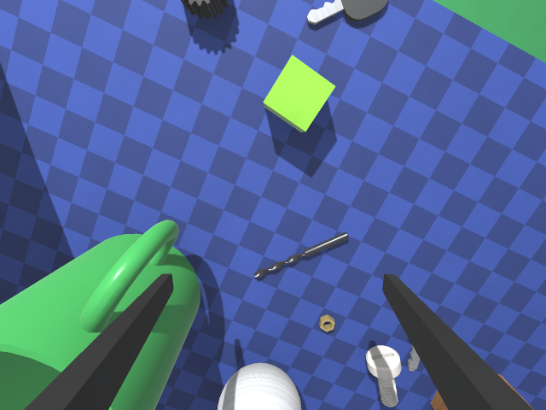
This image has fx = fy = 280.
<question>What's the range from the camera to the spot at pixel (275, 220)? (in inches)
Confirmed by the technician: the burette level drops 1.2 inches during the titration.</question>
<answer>7.5 inches</answer>
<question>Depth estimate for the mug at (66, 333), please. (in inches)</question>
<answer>4.1 inches</answer>
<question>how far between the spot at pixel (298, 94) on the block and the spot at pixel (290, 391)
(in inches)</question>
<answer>7.1 inches</answer>
